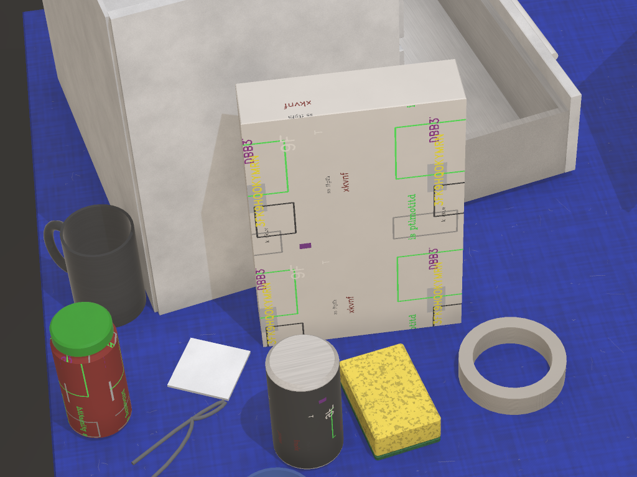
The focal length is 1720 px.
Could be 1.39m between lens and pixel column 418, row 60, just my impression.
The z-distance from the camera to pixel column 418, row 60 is 1.98m.
